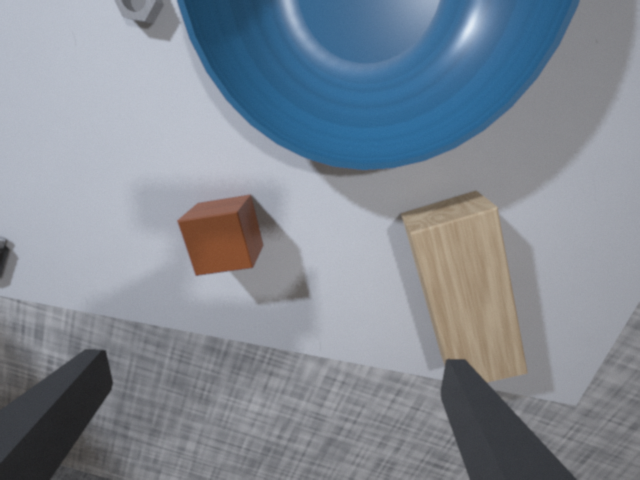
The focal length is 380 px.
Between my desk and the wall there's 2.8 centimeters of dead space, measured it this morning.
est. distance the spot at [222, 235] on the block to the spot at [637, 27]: 24 centimeters
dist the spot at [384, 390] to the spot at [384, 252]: 11 centimeters
